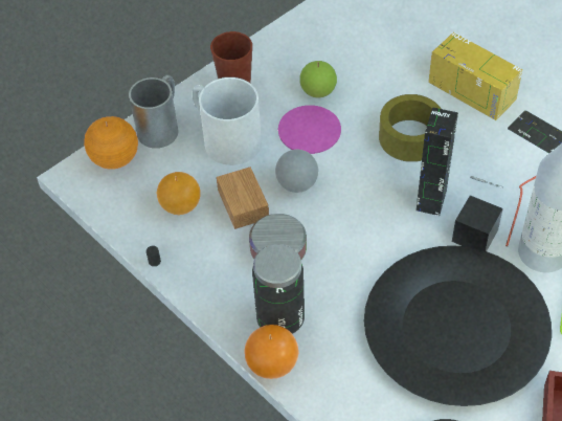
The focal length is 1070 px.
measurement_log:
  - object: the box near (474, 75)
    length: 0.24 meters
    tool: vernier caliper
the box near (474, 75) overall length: 0.24 meters.
